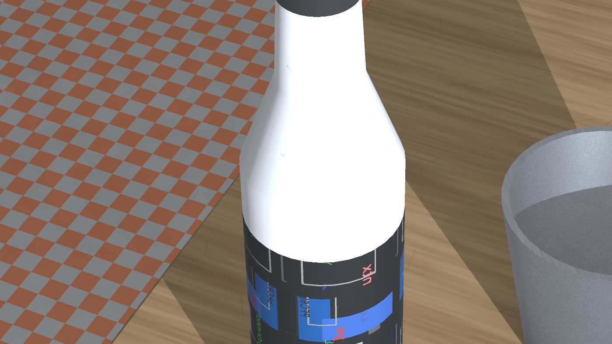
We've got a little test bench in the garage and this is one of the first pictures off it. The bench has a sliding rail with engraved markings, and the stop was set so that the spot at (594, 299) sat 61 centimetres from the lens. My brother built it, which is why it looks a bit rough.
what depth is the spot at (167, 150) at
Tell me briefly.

195.1 centimetres.

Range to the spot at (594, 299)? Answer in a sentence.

The stated value is 61 centimetres.

